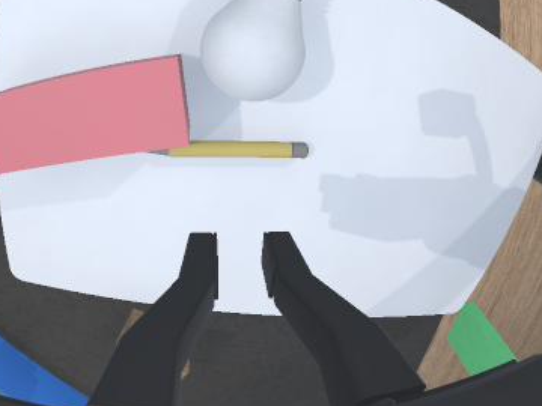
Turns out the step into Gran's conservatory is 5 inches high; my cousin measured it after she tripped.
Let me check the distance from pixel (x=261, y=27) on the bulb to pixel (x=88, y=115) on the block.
About 3.4 inches apart.
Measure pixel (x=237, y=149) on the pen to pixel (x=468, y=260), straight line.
Roughly 10.3 inches in a straight line.
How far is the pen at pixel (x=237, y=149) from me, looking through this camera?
I'd estimate 7.4 inches.
